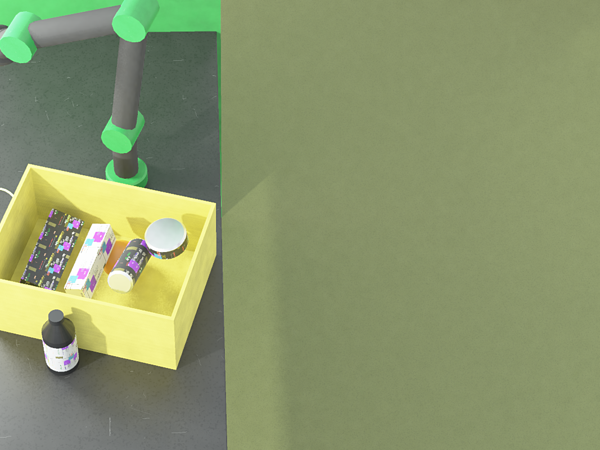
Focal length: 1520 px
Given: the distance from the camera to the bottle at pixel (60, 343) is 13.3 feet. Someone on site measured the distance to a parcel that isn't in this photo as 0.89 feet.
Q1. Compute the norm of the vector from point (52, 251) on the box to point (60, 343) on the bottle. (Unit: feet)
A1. 1.1 feet.

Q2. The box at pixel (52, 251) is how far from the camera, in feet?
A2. 14.1 feet.

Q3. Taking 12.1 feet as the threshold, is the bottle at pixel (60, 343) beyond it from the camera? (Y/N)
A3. Y.

